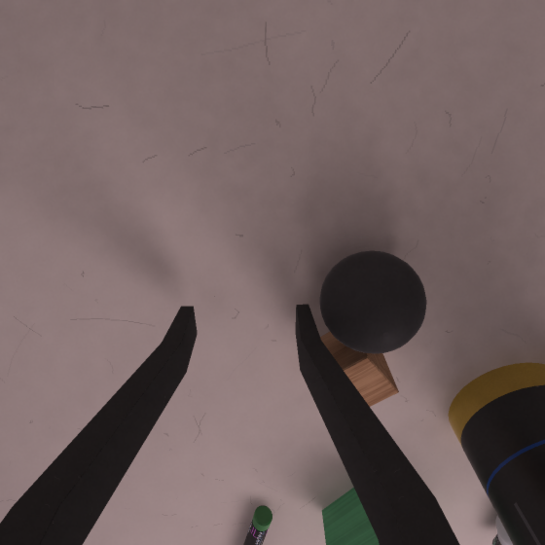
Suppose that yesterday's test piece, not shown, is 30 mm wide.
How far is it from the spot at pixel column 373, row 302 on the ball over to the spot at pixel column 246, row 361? 85 mm
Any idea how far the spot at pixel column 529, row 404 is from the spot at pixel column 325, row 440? 108 mm
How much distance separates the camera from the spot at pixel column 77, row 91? 116 mm
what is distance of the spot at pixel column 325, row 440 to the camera 208 mm
